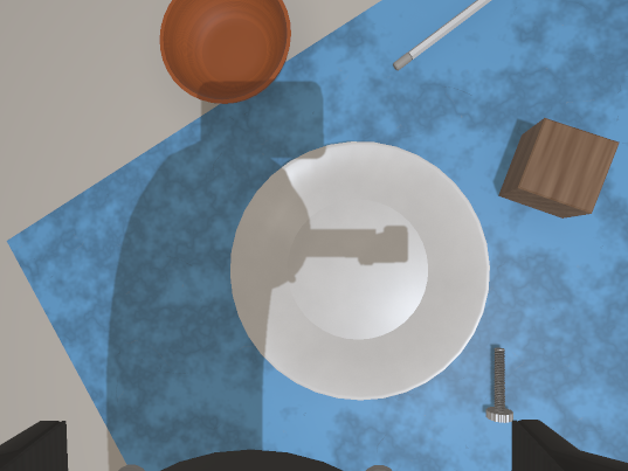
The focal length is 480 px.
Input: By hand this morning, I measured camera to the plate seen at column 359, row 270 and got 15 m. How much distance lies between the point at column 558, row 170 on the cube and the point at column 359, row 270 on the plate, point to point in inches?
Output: 6.2in
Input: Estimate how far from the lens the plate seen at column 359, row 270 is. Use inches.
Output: Roughly 15in. The 15 m figure must have the wrong number or unit.
